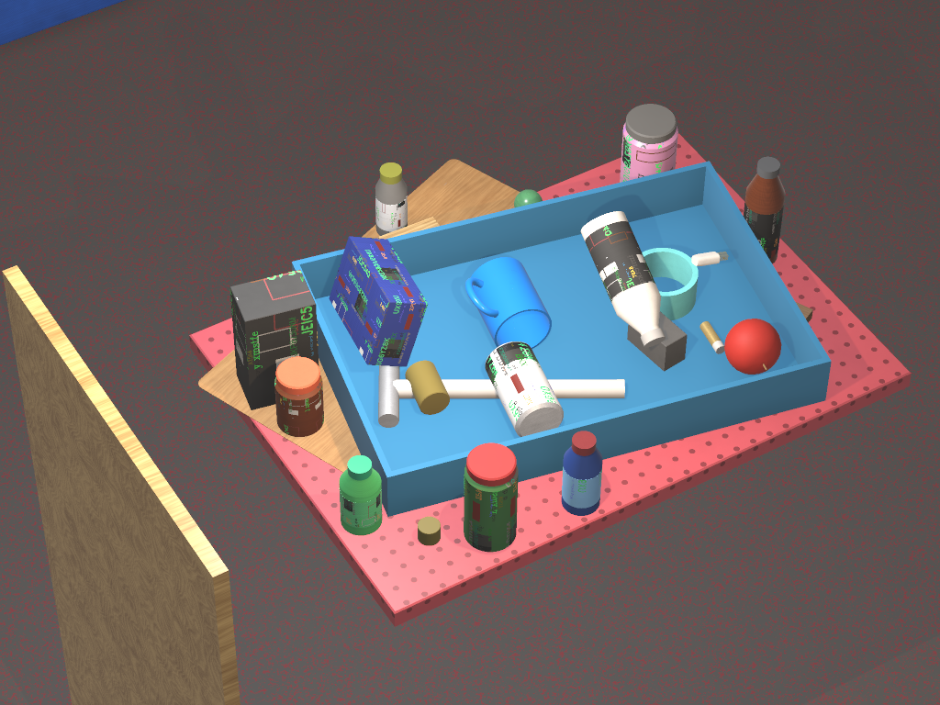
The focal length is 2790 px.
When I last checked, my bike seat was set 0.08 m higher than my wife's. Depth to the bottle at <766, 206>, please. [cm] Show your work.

Actual size ≈ 5.0 cm
Edge pixels: (745, 207), (782, 211)
Size in pixels = sqrt((782 - 745)^2 + (211 - 207)^2) = 37 px
Depth = focal length * actual size / size in pixels = 2790 * 5.0 / 37 = 377.0 cm
